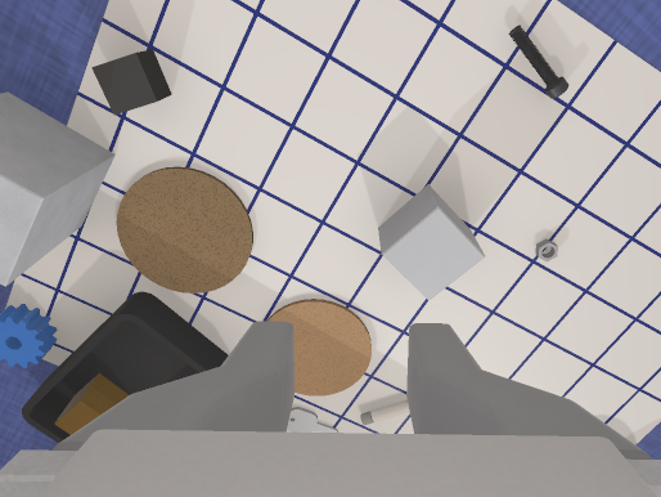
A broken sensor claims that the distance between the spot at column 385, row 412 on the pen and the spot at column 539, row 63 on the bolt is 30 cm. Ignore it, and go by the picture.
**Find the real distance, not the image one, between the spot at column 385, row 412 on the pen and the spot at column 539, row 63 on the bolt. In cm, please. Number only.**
27.7

